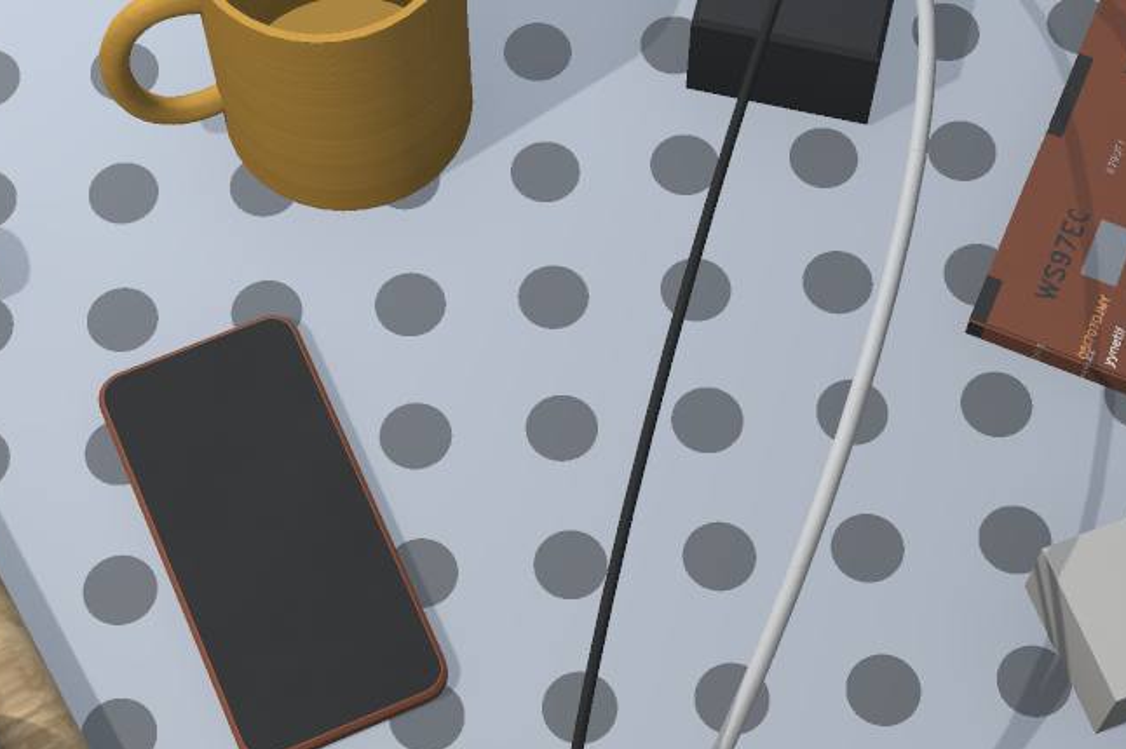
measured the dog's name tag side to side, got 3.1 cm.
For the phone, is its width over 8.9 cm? No
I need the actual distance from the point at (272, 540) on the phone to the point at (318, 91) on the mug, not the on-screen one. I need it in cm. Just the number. 14.8
